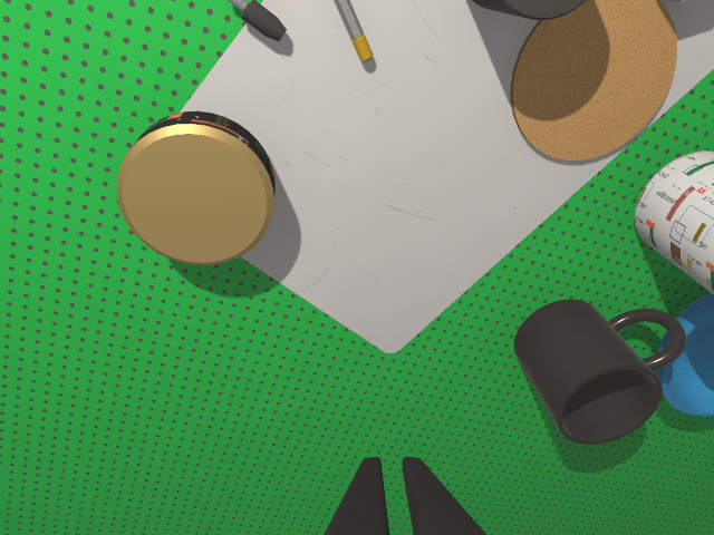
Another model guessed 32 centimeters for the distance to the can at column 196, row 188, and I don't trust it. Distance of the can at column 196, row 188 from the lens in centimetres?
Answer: 28.3 cm
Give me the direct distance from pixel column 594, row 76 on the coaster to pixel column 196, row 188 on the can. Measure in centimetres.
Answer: 24.2 cm
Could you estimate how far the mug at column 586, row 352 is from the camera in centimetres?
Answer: 35.1 cm
